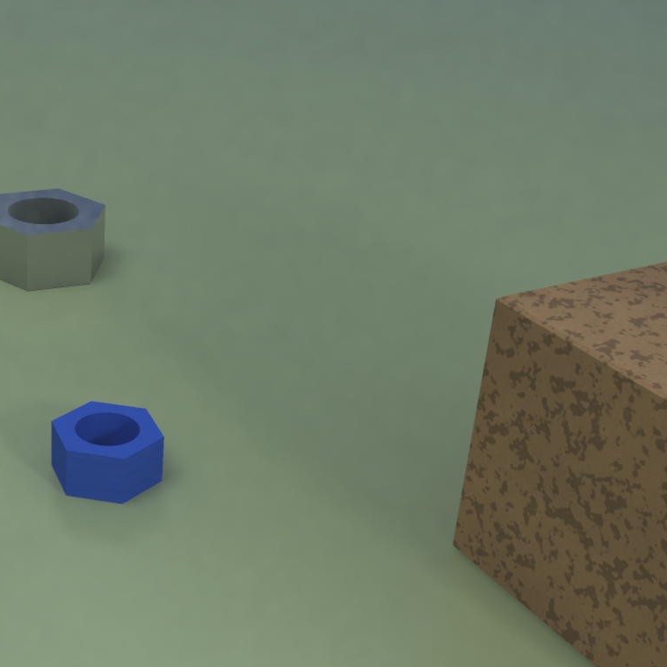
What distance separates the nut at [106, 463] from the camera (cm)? 32.9 centimetres
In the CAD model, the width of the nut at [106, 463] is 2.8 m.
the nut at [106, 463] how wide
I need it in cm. Roughly 2.8 centimetres. The 2.8 m figure must have the wrong number or unit.
